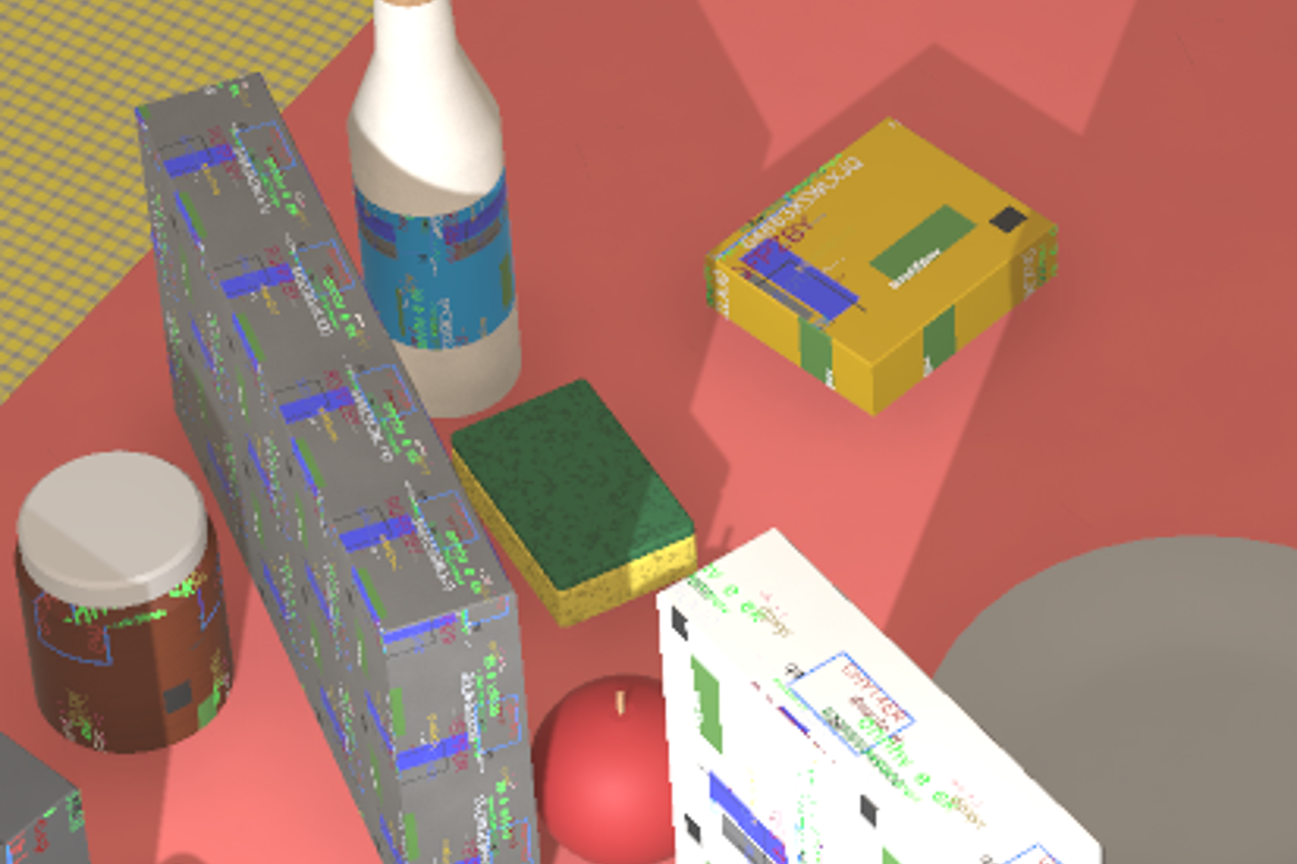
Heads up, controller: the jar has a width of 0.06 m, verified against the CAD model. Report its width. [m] 0.06 m
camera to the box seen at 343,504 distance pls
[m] It's 2.3 m away.
